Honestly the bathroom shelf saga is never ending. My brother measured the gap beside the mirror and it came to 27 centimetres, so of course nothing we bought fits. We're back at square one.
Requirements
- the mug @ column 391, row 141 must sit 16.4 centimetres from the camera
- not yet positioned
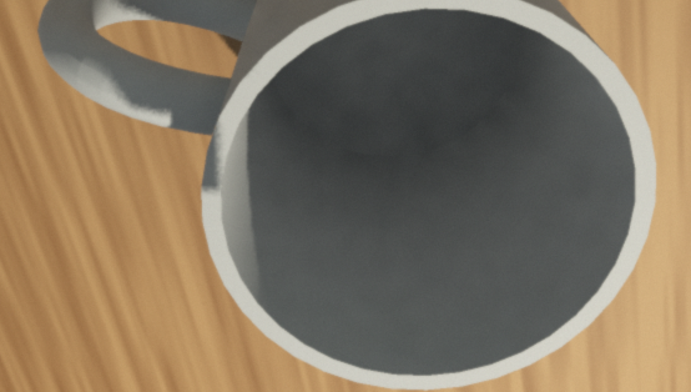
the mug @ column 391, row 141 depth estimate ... 22.8 centimetres
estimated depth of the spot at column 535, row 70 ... 20.1 centimetres
